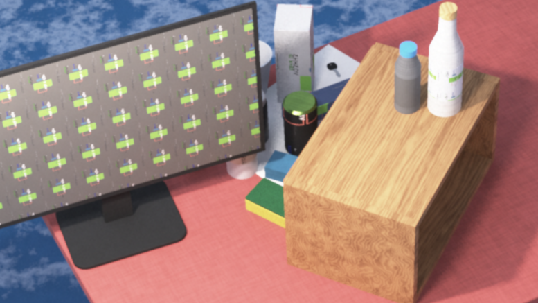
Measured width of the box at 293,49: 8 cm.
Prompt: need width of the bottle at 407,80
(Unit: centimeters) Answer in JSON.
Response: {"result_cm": 5}

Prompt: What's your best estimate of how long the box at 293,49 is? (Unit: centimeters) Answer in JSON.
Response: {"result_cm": 19}

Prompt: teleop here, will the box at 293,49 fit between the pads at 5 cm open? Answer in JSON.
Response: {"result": false}

